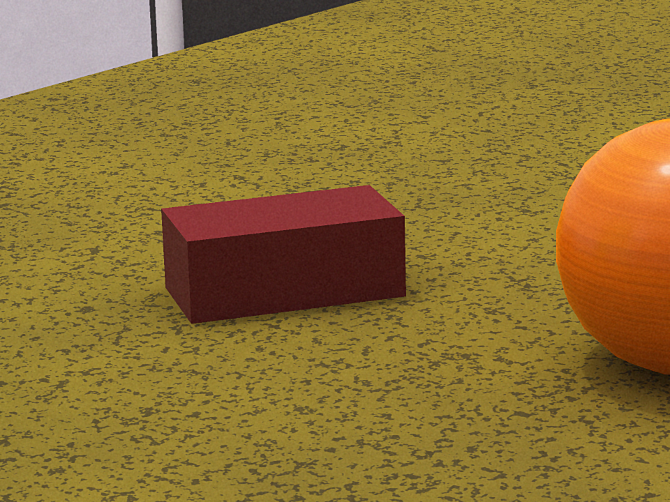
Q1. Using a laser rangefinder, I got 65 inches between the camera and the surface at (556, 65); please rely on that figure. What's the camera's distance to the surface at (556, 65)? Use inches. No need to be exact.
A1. 65

